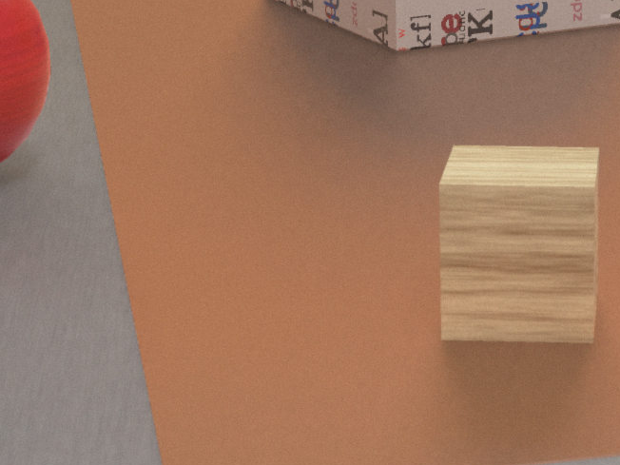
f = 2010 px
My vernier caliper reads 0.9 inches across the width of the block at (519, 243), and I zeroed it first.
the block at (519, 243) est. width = 0.9 inches
